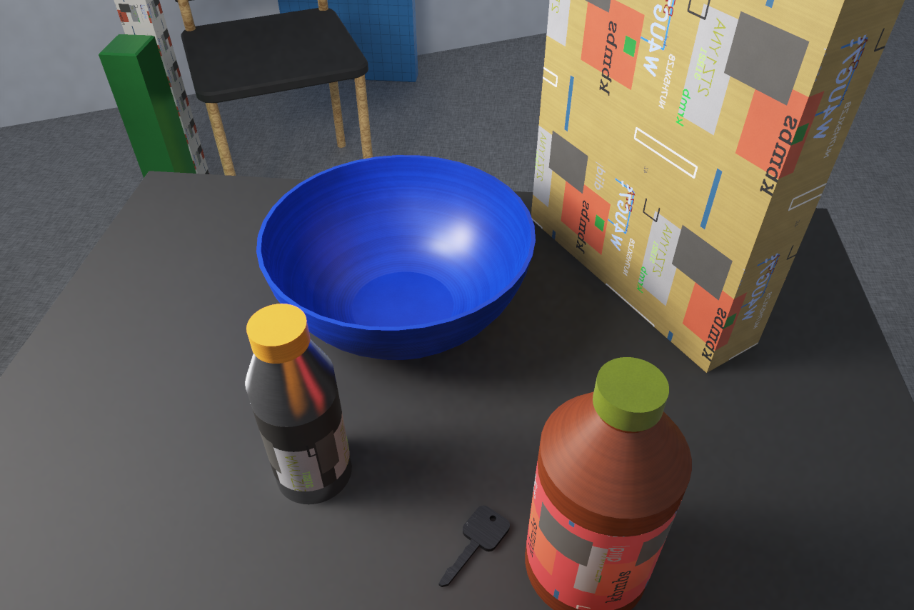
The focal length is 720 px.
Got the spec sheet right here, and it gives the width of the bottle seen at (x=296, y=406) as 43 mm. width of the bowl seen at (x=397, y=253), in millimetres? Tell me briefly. 178 mm wide.
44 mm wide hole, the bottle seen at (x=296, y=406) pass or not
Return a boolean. true
